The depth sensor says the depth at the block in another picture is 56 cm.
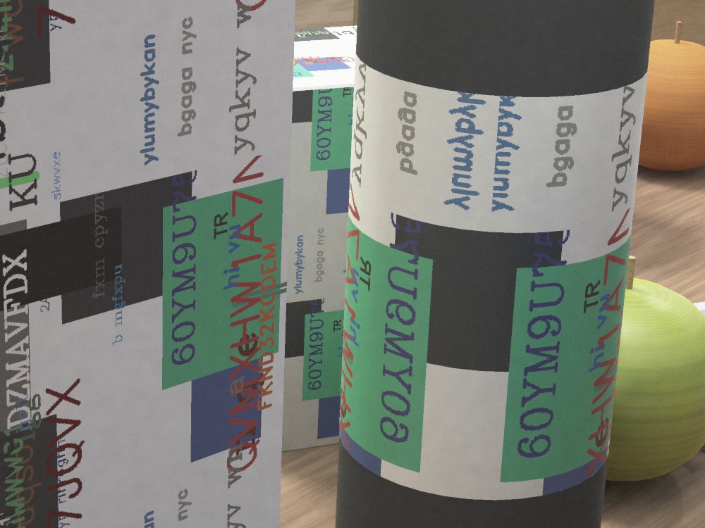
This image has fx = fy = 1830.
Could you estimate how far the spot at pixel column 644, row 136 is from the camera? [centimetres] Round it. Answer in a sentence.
The depth of the spot at pixel column 644, row 136 is 85 cm.
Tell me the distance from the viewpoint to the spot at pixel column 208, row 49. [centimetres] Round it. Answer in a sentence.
Along the camera's viewing axis, the spot at pixel column 208, row 49 is 30 cm out.
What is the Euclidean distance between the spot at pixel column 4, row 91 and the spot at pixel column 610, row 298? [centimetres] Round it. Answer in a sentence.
The straight-line distance between the spot at pixel column 4, row 91 and the spot at pixel column 610, row 298 is 23 cm.
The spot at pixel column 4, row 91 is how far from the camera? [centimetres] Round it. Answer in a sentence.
The camera depth at the spot at pixel column 4, row 91 is 28 cm.
